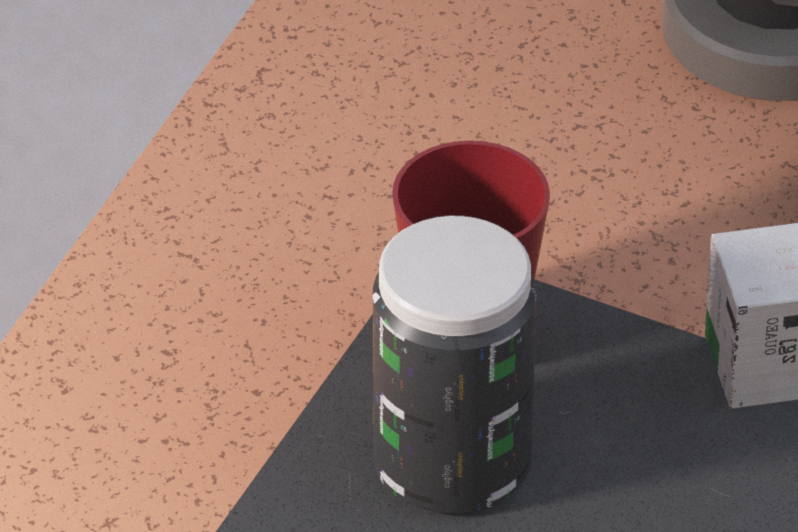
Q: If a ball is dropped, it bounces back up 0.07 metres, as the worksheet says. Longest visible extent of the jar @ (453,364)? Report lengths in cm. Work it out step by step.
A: Depth ≈ 244.1 cm
Endpoints: (454, 216), (454, 512)
Size in the image = 512 - 216 = 296 px
Focal length ≈ 4560 px
Actual size = depth * size in the image / focal length = 244.1 * 296 / 4560 = 15.8 cm
